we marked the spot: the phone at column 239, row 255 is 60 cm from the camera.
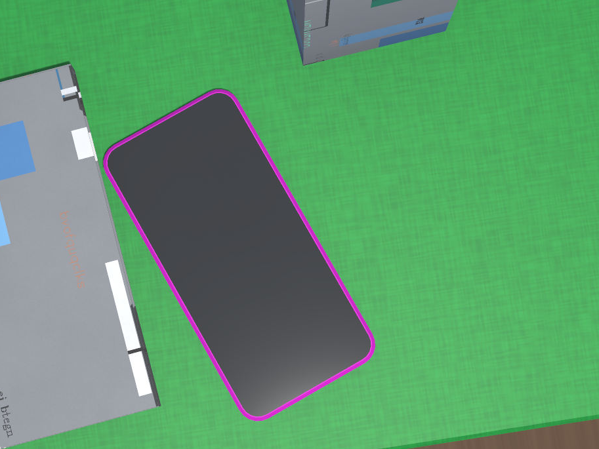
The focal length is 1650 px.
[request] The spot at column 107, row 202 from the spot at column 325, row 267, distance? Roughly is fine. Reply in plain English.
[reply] From the spot at column 107, row 202 to the spot at column 325, row 267 it is 8 cm.
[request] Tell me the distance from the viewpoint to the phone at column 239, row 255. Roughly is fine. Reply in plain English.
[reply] Along the camera's viewing axis, the phone at column 239, row 255 is 60 cm out.
